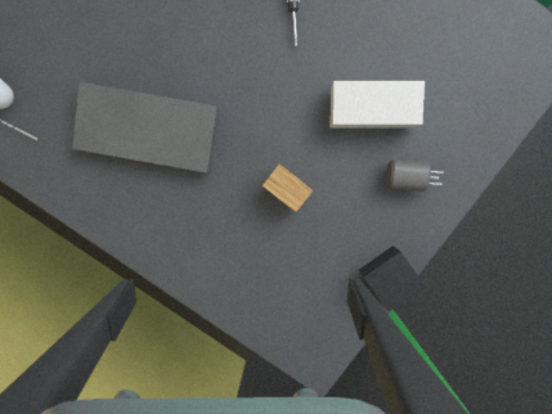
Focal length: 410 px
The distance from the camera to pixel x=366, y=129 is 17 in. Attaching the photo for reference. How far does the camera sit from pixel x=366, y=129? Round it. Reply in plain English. The distance between the lens and pixel x=366, y=129 is 17 in.
